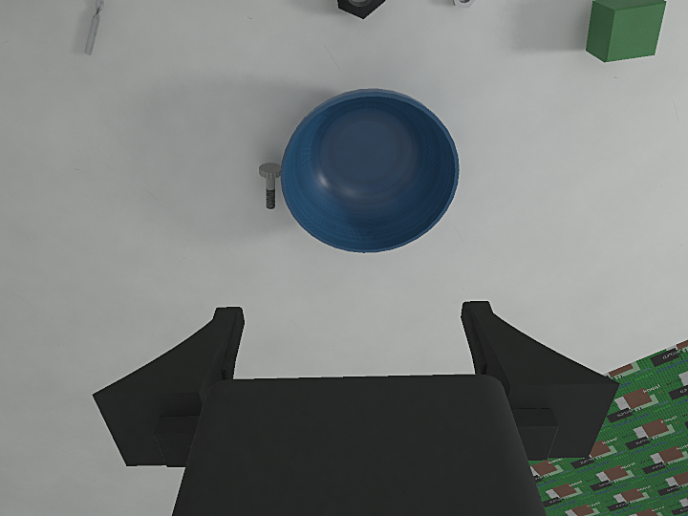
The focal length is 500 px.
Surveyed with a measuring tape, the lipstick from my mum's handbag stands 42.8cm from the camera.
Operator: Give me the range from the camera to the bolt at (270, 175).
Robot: 40.6cm
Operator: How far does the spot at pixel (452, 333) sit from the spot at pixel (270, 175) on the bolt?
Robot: 27.1cm
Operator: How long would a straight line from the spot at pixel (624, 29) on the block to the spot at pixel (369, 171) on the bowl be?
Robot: 20.5cm
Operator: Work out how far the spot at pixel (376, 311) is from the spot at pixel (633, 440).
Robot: 190.7cm
